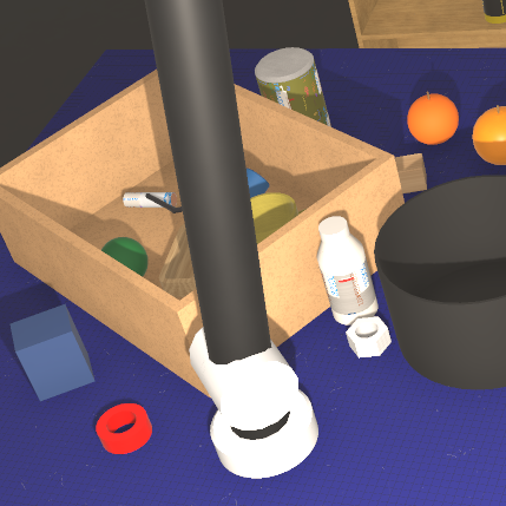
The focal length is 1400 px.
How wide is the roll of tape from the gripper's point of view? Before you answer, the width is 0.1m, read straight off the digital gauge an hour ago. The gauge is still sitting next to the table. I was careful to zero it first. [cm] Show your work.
True size ≈ 10.0 cm (your figure)
No estimate is needed, so the answer is 10.0 cm.
